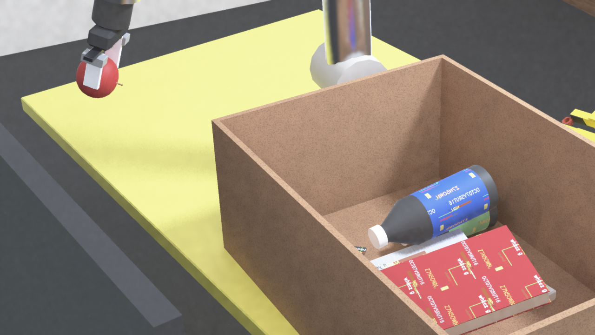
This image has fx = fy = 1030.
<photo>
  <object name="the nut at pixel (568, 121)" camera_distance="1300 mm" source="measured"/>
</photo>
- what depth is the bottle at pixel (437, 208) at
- approximately 1093 mm
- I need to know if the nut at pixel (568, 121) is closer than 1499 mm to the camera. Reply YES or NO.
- YES
